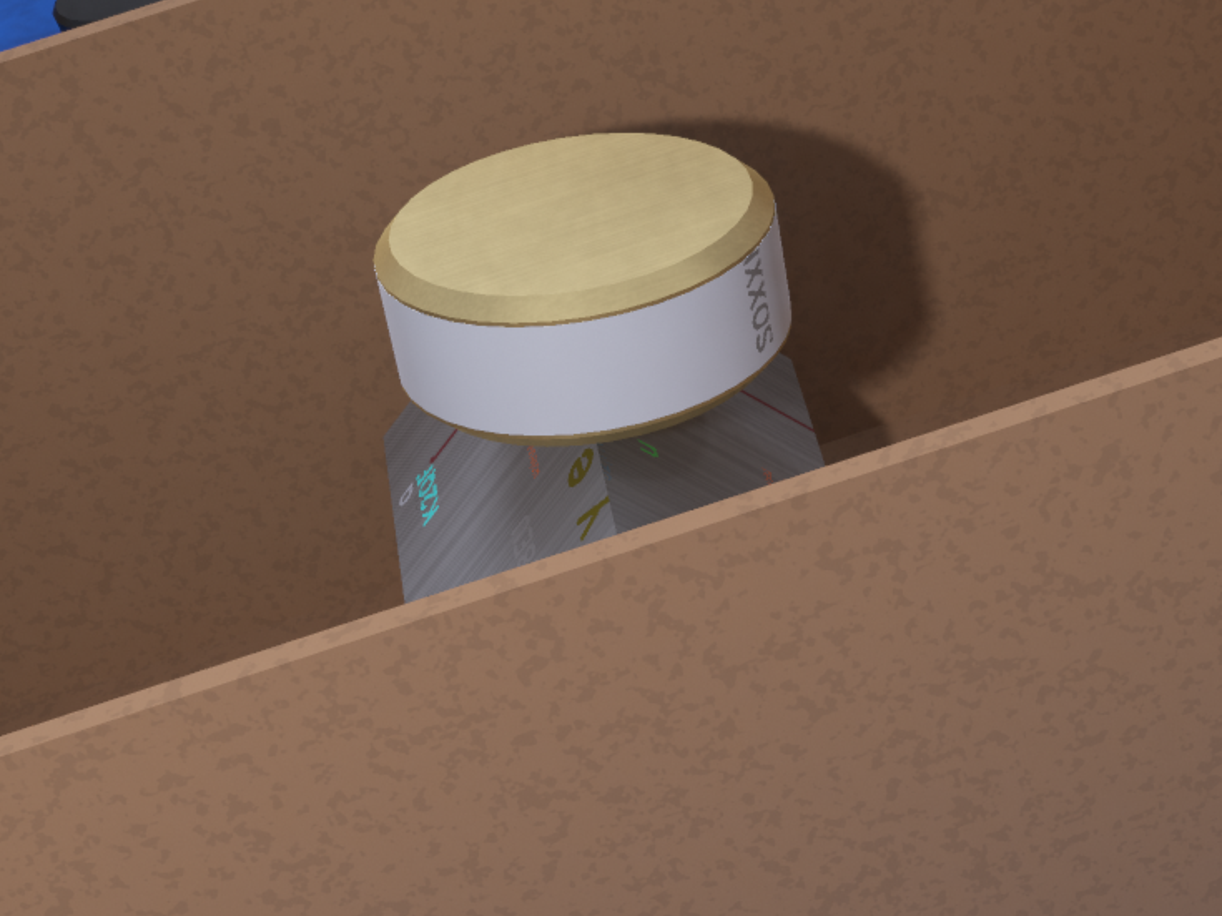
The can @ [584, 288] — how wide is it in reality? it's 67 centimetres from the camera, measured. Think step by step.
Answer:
Distance: about 67.0 cm (as stated)
Endpoints: (390, 328), (781, 250)
Size in pixels = sqrt((781 - 390)^2 + (328 - 250)^2) = 399 px
Focal length: about 3240 px
True size = distance * size in pixels / focal length = 67.0 * 399 / 3240 = 8.3 cm
